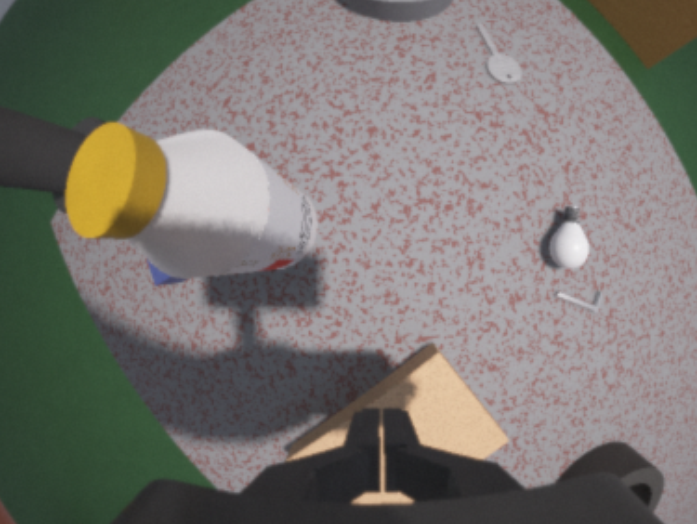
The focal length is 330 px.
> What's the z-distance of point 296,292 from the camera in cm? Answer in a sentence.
Point 296,292 has a depth from the camera of 21.1 cm.
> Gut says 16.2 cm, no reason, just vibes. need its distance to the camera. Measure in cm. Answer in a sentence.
Point 296,292 has a depth from the camera of 21.1 cm.
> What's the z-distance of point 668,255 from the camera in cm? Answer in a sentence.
The depth at point 668,255 is 17.6 cm.
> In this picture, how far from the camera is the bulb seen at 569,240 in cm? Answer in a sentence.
Seen from the camera, the bulb seen at 569,240 lies at a depth of 16.6 cm.
